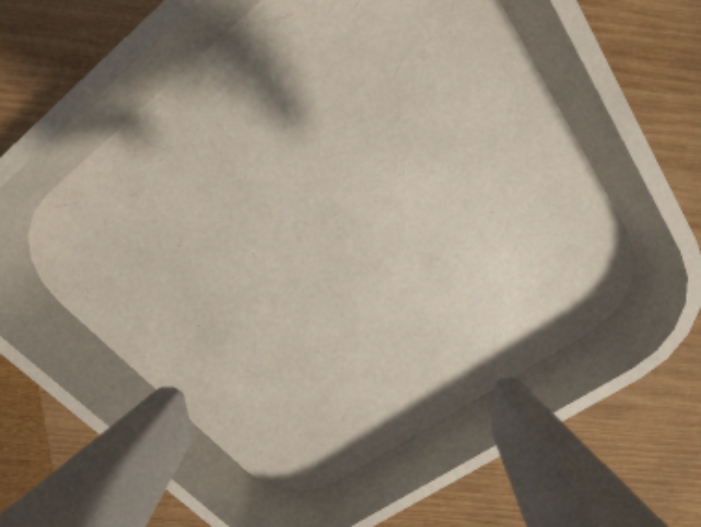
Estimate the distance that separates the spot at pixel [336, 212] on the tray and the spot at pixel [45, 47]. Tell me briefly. Looks like 159 millimetres.
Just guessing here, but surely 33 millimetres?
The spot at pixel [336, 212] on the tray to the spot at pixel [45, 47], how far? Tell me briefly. Around 159 millimetres.
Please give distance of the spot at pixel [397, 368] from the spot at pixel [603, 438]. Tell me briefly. Just about 153 millimetres.
